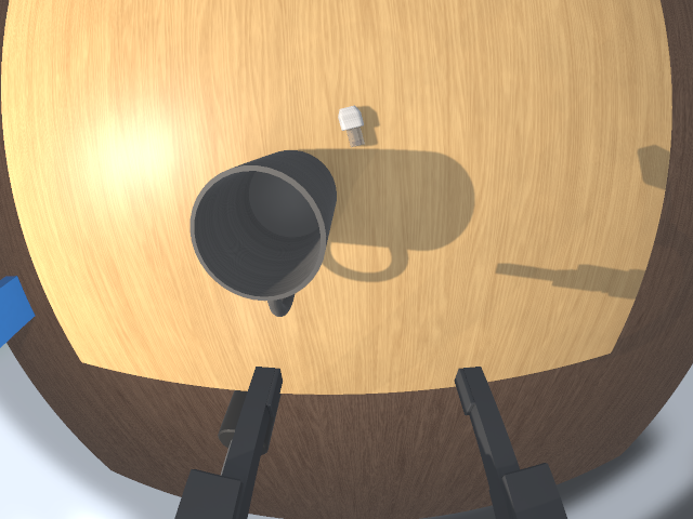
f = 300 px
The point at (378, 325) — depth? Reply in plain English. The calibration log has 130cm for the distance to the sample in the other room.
Measured from the camera, the point at (378, 325) is 31.5cm away.
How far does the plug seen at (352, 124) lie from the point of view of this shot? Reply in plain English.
The plug seen at (352, 124) is at a depth of 21.6cm.
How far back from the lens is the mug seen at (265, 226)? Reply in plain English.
Along the camera's viewing axis, the mug seen at (265, 226) is 26.5cm out.
